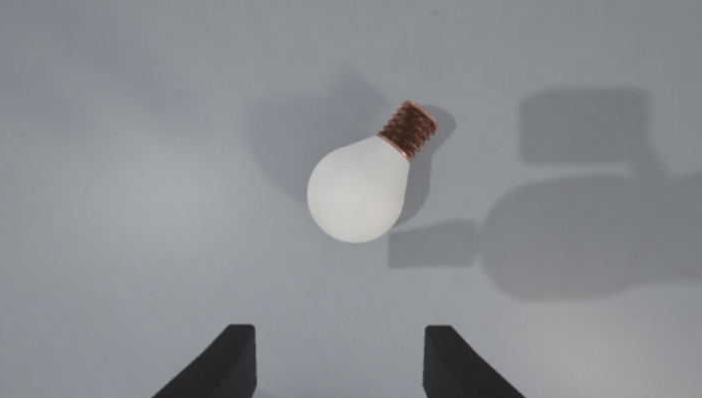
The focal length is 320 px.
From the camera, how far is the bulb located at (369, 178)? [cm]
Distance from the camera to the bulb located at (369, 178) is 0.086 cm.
0.086 cm can't be right. It looks like about 16.2 cm.
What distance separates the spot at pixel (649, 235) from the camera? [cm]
22.7 cm
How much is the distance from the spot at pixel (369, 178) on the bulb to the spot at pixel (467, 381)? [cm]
10.3 cm
